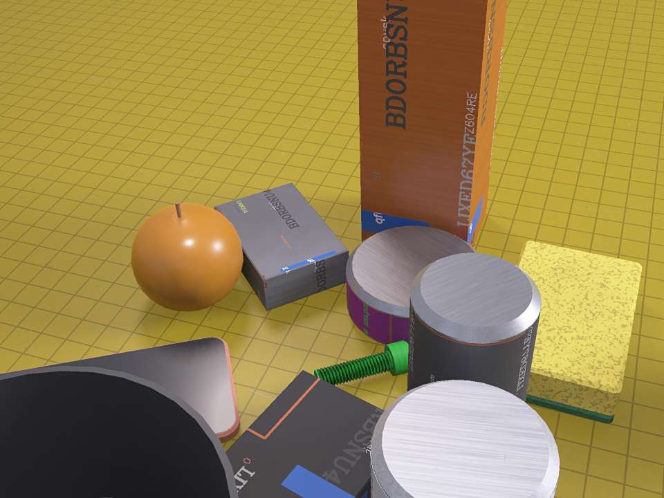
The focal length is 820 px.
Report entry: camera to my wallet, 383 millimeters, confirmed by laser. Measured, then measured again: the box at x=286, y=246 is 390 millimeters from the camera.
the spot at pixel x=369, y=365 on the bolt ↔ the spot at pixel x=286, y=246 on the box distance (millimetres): 78
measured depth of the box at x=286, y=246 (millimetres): 390
